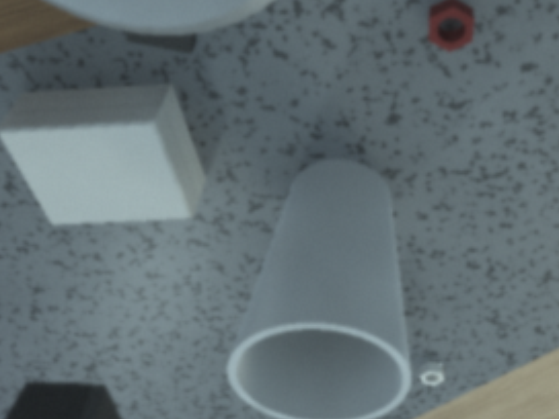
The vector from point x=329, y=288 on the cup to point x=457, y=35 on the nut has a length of 10 cm.
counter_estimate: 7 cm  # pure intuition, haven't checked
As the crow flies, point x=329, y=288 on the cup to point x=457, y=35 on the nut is 10 cm.
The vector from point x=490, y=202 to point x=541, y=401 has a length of 199 cm.
